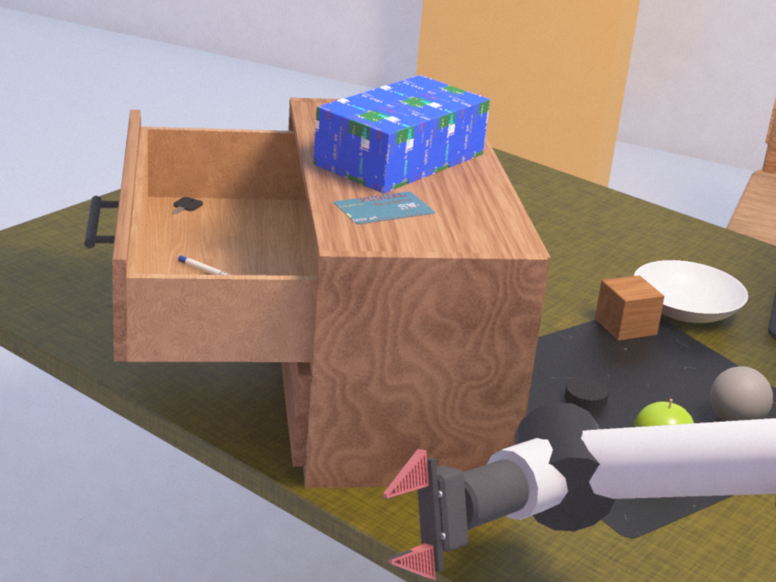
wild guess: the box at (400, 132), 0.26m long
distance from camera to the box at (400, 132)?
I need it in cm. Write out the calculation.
Physical size ≈ 19.6 cm
Edge pixels: (314, 161), (488, 107)
Size in pixels = sqrt((488 - 314)^2 + (161 - 107)^2) = 182 px
Focal length ≈ 1310 px
Depth = focal length * physical size / size in pixels = 1310 * 19.6 / 182 = 141.1 cm
